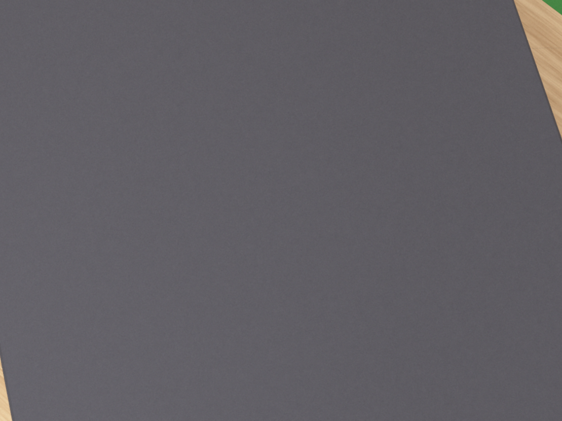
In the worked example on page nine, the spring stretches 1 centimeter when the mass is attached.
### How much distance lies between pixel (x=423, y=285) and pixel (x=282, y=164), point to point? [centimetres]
5.1

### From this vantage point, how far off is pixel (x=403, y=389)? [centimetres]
38.9

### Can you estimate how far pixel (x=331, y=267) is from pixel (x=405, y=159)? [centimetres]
3.7

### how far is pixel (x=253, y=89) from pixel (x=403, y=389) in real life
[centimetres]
9.4

